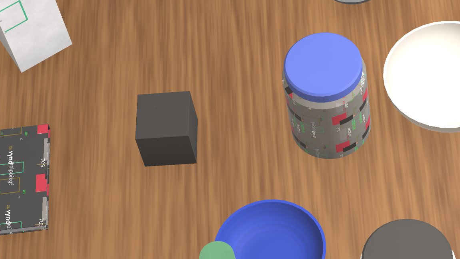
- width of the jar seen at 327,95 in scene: 0.08 meters
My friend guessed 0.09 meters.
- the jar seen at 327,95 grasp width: 0.08 meters
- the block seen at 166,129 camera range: 1.44 meters
